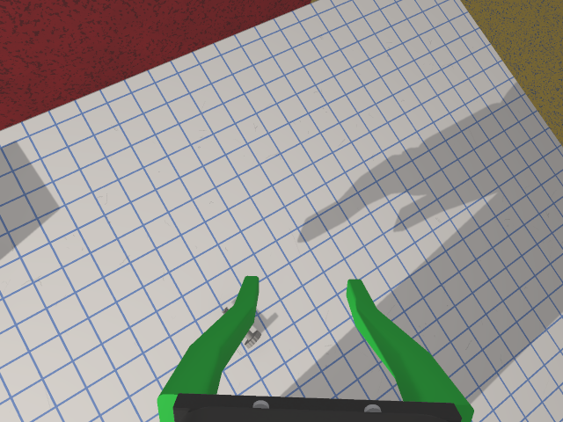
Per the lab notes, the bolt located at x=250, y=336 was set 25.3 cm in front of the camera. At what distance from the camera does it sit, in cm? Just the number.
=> 25.3
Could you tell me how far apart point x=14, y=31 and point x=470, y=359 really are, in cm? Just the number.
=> 62.4
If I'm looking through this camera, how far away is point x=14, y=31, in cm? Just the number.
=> 37.9
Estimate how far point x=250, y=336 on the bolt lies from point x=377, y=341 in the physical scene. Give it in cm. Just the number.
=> 11.5
